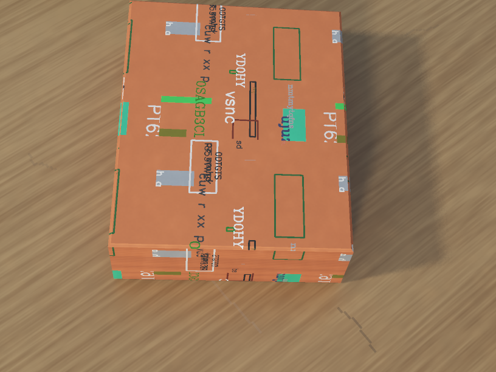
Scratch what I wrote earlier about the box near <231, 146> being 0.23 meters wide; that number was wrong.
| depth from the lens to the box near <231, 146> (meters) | 0.278 |
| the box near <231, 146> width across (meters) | 0.07 |
